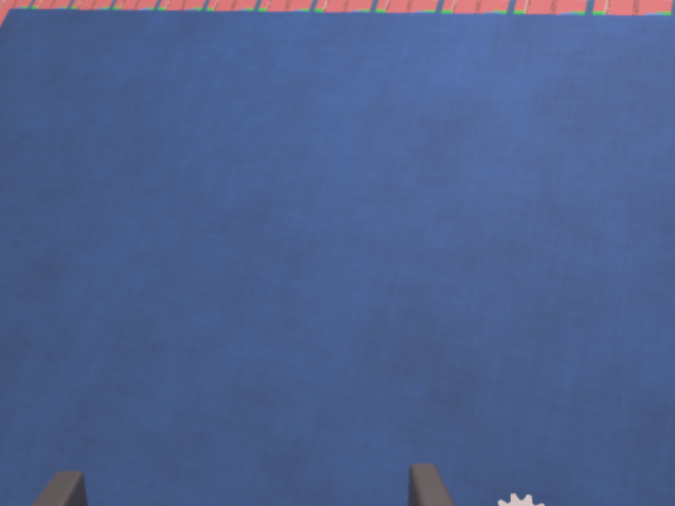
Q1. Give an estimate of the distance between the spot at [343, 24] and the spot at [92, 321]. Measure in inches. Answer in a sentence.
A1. It's about 14.2 inches.

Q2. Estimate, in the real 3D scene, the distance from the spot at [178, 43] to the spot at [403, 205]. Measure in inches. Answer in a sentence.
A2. It's about 12.7 inches.

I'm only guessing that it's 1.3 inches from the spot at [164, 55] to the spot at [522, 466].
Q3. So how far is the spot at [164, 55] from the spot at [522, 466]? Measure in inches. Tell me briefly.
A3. approx 20.4 inches

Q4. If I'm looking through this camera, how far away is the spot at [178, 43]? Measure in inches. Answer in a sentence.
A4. It's roughly 24.9 inches from the lens.

